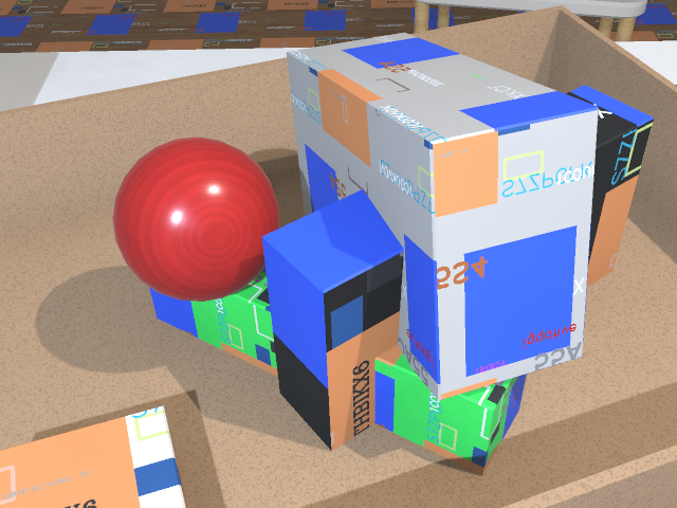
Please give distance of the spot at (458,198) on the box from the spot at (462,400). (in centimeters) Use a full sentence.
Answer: The segment joining the spot at (458,198) on the box and the spot at (462,400) has a length of 8.6cm.
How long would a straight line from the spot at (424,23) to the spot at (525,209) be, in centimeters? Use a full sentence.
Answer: The distance from the spot at (424,23) to the spot at (525,209) is 134.4cm.
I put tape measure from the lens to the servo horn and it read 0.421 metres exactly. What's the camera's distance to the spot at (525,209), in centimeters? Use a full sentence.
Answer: The range from the camera to the spot at (525,209) is 26.7cm.
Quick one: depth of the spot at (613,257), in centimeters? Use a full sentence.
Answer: Seen from the camera, the spot at (613,257) lies at a depth of 40.3cm.
